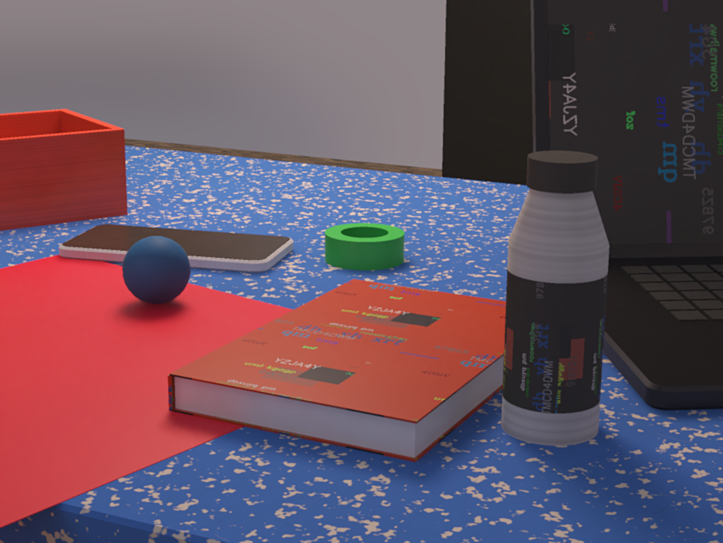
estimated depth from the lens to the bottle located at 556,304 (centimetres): 57.1
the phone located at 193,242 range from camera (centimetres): 90
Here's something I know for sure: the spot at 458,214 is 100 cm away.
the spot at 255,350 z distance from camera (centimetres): 63.5
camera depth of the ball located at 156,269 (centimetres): 74.7
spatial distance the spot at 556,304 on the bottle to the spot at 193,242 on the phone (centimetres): 37.5
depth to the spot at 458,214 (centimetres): 100
